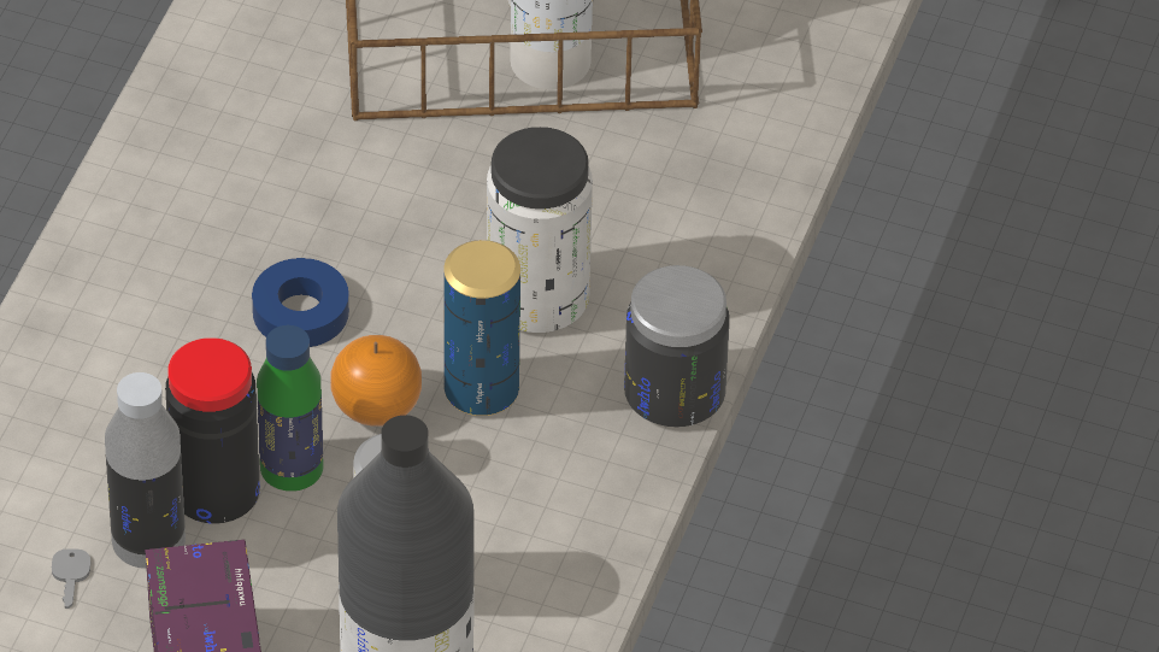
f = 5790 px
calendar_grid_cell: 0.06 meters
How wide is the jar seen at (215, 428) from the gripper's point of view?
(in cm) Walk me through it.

Depth ≈ 394.0 cm
Endpoints: (180, 431), (257, 428)
Size in pixels = √((257 − 180)² + (431 − 428)²) = 77 px
Physical size = depth × size in pixels ÷ focal length = 394.0 × 77 ÷ 5790 = 5.2 cm
